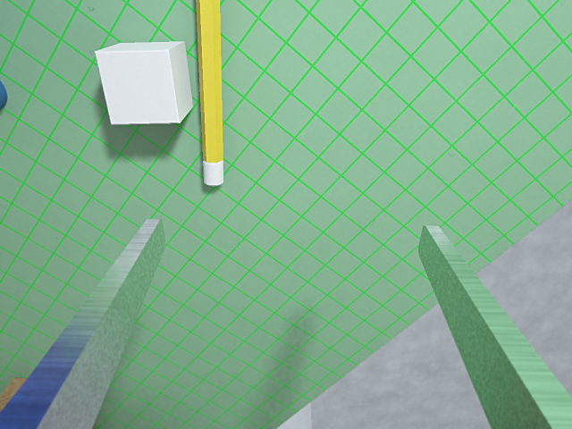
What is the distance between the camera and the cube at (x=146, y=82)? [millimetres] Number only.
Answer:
170
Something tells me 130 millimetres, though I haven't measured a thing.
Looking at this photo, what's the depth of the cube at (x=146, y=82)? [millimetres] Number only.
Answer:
170
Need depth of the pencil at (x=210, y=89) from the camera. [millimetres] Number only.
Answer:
190
